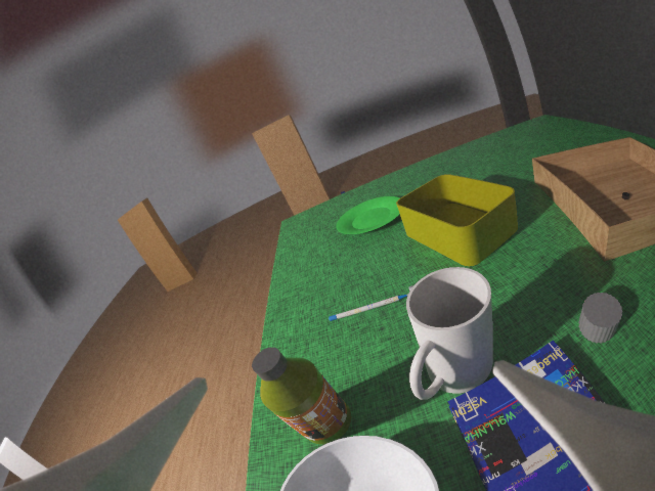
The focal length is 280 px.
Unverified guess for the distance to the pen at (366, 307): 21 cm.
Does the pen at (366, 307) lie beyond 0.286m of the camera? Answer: Yes
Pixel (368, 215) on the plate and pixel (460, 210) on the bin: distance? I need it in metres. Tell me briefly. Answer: They're about 0.238m apart.
